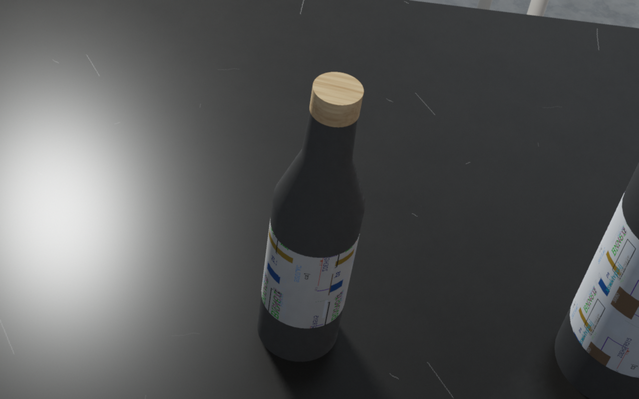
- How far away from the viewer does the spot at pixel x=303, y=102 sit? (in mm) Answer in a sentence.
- Its depth is about 933 mm.
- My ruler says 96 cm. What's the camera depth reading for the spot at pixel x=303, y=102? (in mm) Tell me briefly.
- 960 mm, as you mentioned.
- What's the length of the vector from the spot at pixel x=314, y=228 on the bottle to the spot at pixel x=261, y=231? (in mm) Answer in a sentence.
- It comes to 195 mm.
